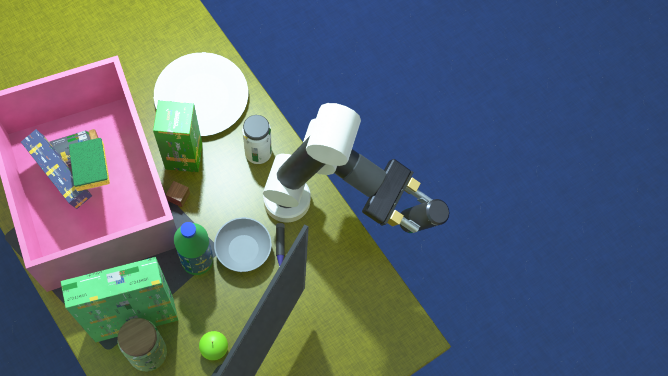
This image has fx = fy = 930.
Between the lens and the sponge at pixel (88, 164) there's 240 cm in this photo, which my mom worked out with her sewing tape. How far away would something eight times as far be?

1920 cm

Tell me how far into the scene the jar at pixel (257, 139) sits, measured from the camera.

around 247 cm

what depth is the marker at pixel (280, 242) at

around 252 cm

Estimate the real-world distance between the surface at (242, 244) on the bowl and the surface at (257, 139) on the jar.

around 29 cm

